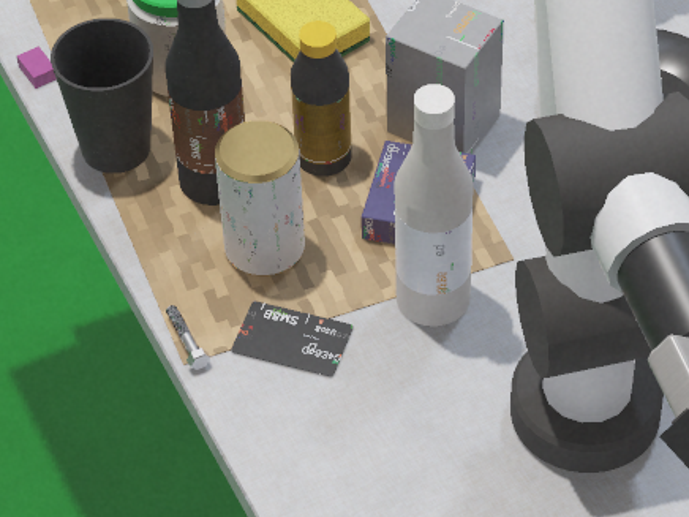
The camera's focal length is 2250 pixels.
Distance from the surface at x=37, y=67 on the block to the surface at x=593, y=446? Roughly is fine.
Roughly 0.6 m.

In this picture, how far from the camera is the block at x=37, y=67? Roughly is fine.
Roughly 2 m.

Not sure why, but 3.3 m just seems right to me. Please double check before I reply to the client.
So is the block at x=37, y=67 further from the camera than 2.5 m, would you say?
No.

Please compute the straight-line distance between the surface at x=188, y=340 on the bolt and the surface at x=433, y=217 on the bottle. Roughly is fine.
Roughly 0.2 m.

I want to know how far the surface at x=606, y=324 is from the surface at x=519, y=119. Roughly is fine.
Roughly 0.4 m.

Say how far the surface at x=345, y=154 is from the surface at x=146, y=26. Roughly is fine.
Roughly 0.2 m.

